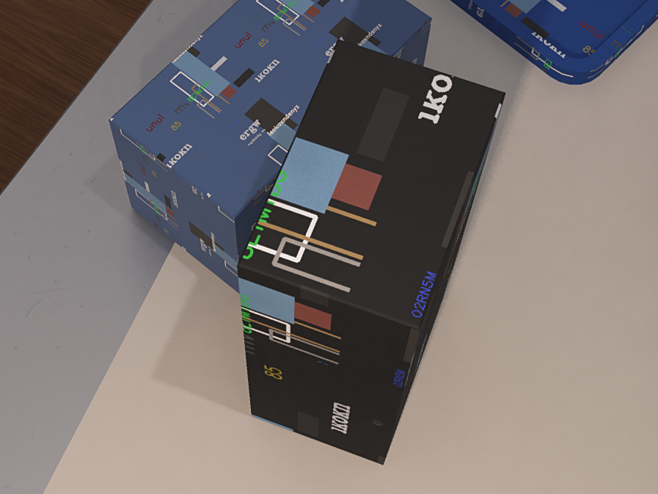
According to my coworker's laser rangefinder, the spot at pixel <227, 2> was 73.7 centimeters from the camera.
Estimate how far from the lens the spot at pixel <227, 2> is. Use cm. 73.7 centimeters
